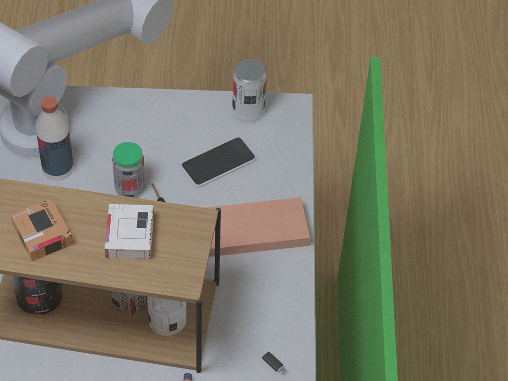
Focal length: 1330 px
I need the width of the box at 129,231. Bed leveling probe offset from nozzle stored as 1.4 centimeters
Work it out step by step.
Depth ≈ 222.8 cm
Opposite edges: (106, 230), (152, 232)
Span in pixels = √((152 - 106)² + (232 - 230)²) = 46 px
Physical span = depth · span in pixels / focal length = 222.8 · 46 / 1330 = 7.7 cm
